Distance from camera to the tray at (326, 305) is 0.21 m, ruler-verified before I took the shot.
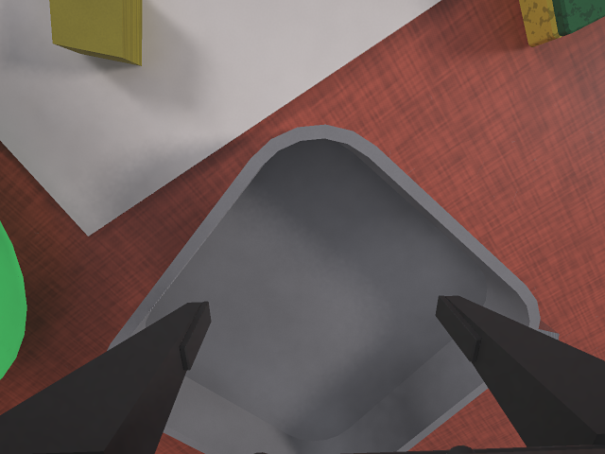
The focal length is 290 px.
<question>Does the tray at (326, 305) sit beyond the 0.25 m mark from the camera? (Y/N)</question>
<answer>N</answer>
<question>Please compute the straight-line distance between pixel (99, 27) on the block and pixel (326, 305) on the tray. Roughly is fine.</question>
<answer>0.2 m</answer>
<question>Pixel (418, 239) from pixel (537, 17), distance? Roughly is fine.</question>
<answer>0.13 m</answer>
